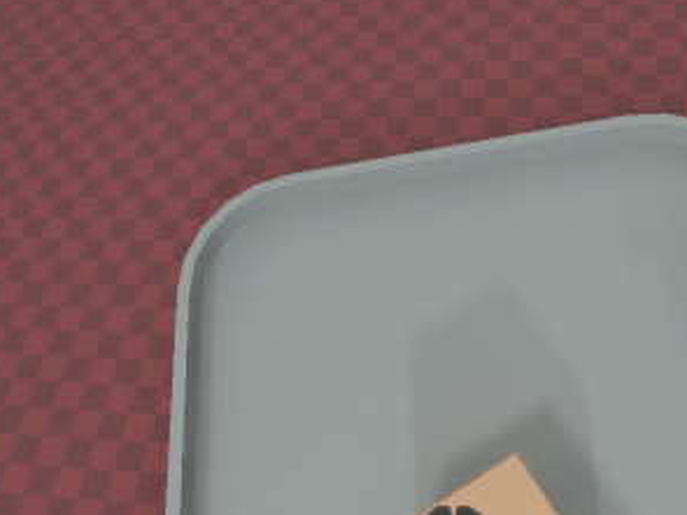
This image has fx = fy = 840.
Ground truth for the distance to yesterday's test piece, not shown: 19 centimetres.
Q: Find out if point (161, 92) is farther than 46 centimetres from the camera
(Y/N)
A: N
